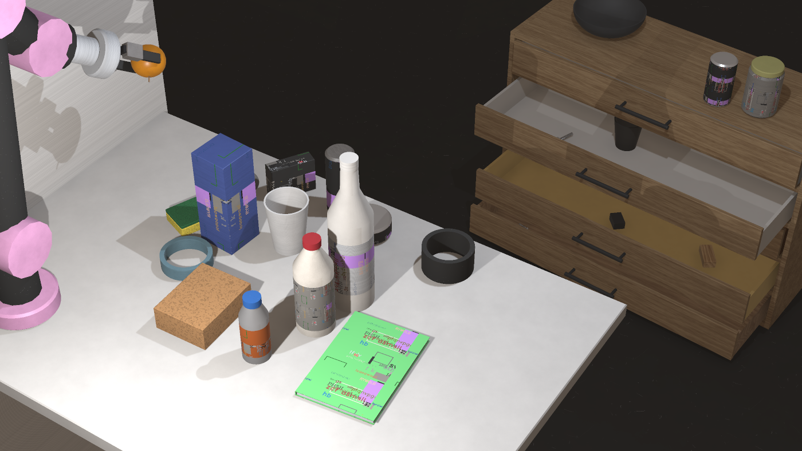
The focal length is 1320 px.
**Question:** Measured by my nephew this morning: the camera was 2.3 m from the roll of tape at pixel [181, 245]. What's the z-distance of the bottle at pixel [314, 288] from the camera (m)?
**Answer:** 2.07 m

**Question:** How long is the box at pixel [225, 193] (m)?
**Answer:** 0.21 m

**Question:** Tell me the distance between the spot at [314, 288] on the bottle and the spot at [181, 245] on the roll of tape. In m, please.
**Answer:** 0.34 m

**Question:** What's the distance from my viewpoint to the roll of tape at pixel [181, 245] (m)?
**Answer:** 2.3 m

